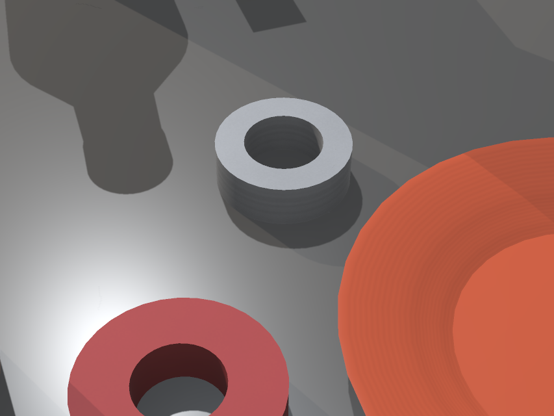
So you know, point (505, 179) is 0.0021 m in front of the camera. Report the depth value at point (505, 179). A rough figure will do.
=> That 0.0021 m doesn't fit this picture. I'd estimate 0.41 m.
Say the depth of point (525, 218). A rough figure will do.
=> 0.4 m
